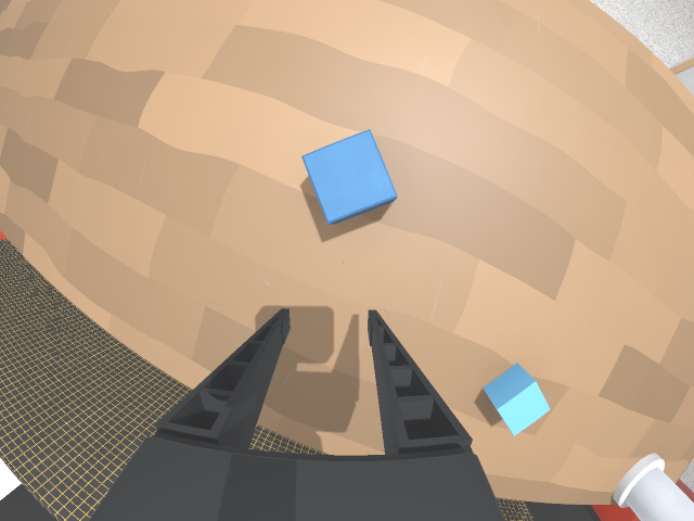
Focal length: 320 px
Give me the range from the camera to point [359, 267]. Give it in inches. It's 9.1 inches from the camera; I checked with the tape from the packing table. 9.1
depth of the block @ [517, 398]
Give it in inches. 7.7
